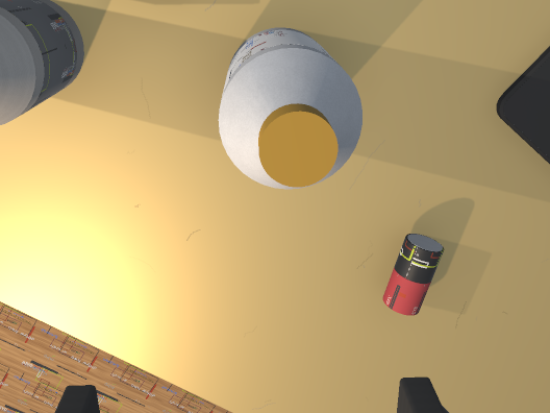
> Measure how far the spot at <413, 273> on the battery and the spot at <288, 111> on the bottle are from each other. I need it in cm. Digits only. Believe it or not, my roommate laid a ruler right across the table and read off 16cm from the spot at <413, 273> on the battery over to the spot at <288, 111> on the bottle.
16
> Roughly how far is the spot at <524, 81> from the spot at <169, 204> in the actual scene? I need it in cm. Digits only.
19
